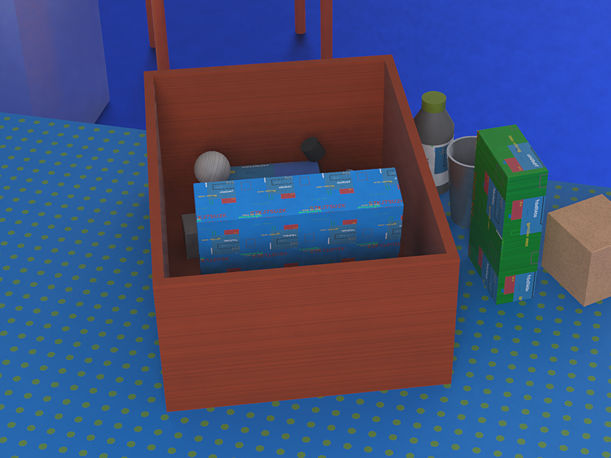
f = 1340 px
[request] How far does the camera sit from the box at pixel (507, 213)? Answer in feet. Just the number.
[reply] 4.7
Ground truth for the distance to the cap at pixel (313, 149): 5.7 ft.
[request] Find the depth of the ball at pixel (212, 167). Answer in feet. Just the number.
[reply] 5.5
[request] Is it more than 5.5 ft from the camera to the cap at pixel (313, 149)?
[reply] Yes
